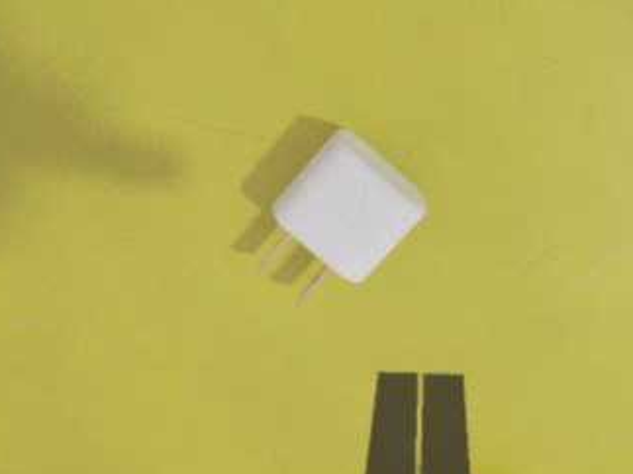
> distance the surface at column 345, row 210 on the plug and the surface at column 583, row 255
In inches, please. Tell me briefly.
Approximately 2.5 inches.
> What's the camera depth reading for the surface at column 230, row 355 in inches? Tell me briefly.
Around 9.2 inches.
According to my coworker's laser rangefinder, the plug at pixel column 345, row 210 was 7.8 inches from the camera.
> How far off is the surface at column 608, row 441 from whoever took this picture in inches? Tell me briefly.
Depth: 8.8 inches.
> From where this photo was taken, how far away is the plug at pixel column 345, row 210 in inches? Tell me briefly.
Based on your figure, 7.8 inches.
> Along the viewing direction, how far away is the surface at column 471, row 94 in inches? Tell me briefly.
8 inches.
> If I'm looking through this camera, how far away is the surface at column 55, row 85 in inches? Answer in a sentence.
That's 8.6 inches.
